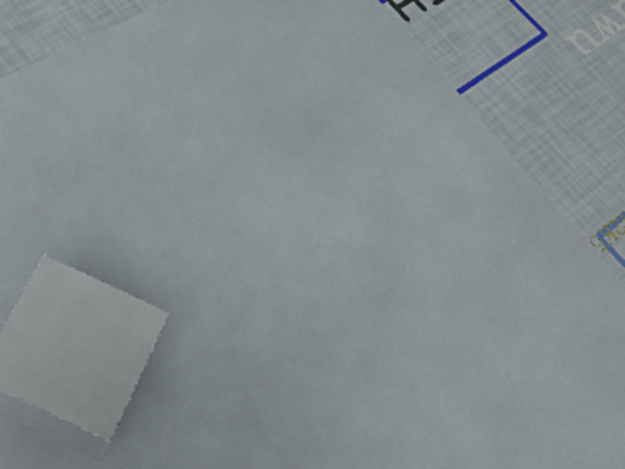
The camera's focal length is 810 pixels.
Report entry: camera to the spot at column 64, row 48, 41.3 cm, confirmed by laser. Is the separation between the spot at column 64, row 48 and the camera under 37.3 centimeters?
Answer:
no
